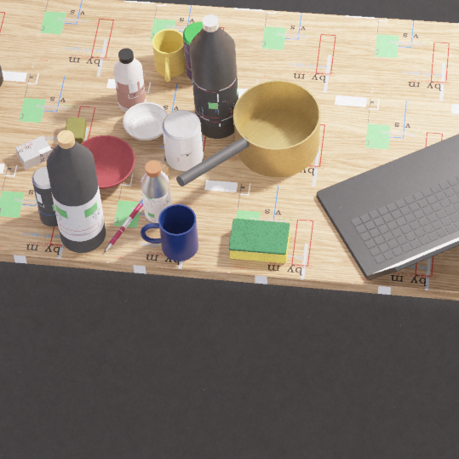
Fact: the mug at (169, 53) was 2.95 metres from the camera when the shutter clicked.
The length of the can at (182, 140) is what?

Approx. 0.1 metres.

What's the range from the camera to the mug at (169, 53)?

2.95 metres.

